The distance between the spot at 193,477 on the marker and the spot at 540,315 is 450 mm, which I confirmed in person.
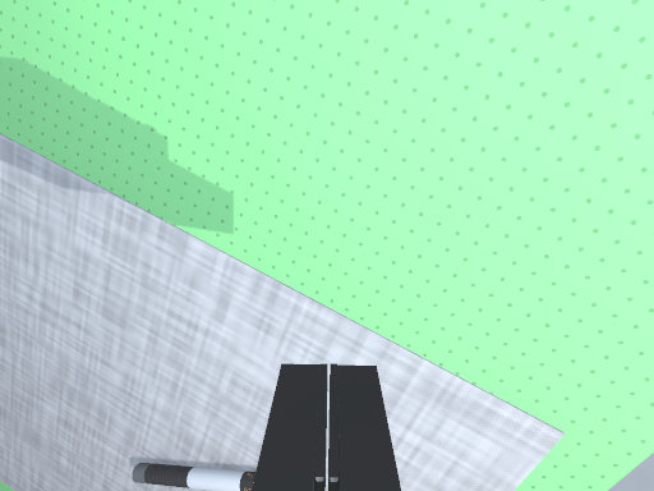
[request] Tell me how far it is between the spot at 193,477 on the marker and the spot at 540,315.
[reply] 450 mm
